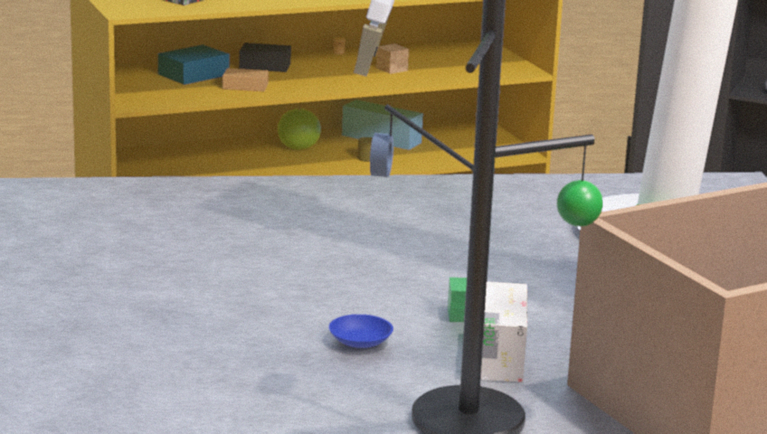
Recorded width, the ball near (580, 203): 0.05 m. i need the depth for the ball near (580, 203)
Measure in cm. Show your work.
True span ≈ 5.0 cm (given)
Endpoints: (564, 219), (595, 187)
Span in pixels = √((595 − 564)² + (219 − 187)²) = 45 px
Focal length ≈ 1740 px
Distance = focal length × true span / span in pixels = 1740 × 5.0 / 45 = 193.3 cm
